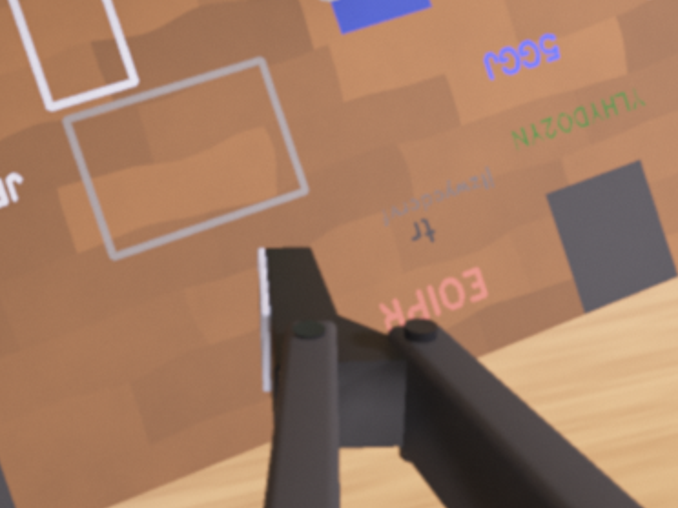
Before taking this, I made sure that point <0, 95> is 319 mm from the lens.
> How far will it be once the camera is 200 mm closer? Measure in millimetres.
119 mm
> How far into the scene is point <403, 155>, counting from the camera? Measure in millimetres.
368 mm
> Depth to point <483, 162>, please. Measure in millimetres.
379 mm
